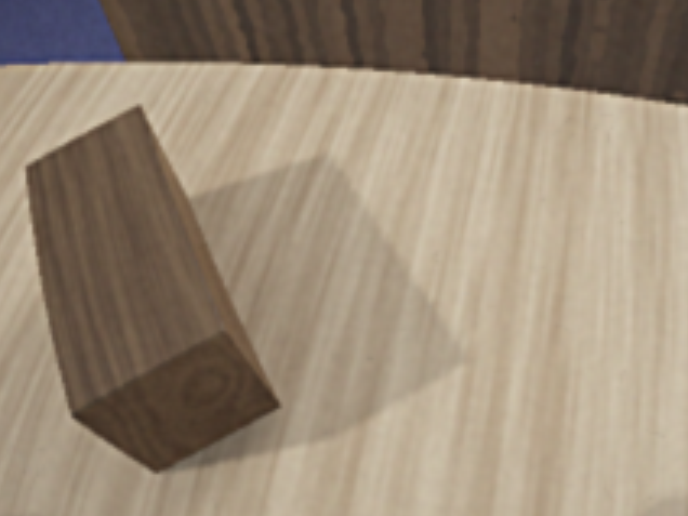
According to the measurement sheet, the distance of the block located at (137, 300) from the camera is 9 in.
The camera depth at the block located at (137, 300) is 9 in.
